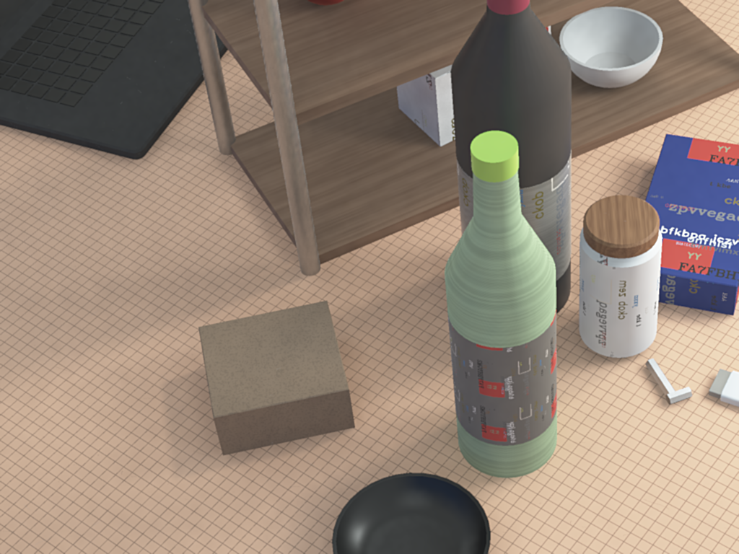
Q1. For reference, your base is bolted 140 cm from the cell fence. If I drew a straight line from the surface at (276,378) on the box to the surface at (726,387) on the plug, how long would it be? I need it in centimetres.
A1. About 34.7 centimetres.

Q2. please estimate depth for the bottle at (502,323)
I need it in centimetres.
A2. Roughly 107.9 centimetres from the viewpoint.

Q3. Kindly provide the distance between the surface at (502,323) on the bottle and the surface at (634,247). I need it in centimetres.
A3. 15.8 centimetres

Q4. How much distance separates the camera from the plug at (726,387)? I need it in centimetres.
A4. The plug at (726,387) sits about 123.6 centimetres away.

